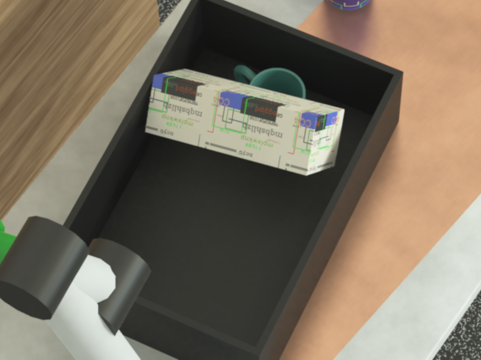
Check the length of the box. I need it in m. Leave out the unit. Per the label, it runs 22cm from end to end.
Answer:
0.22
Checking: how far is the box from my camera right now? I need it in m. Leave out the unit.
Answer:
2.31
